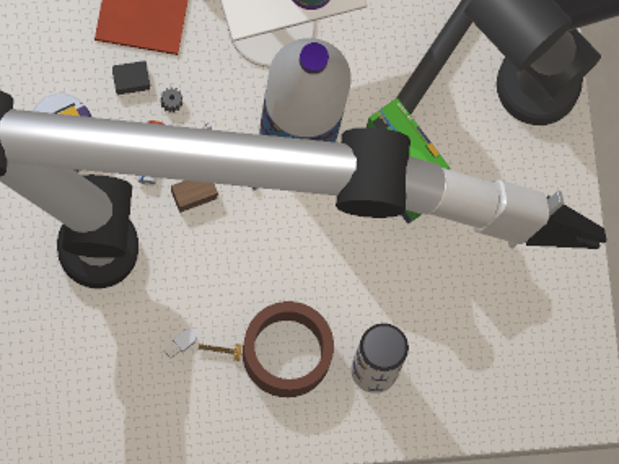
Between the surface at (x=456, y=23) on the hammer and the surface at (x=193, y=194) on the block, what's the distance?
0.36 metres.

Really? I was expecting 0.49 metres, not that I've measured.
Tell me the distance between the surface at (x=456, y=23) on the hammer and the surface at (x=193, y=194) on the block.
0.36 metres.

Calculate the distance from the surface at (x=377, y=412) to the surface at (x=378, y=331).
0.15 metres.

